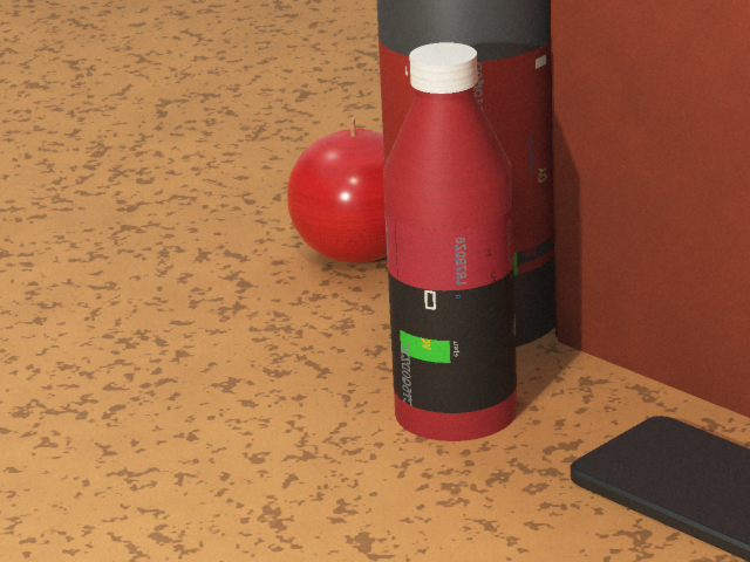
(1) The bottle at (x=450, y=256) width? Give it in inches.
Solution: about 2.3 inches
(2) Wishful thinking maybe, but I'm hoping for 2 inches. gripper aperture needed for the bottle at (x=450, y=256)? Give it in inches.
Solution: about 2.3 inches
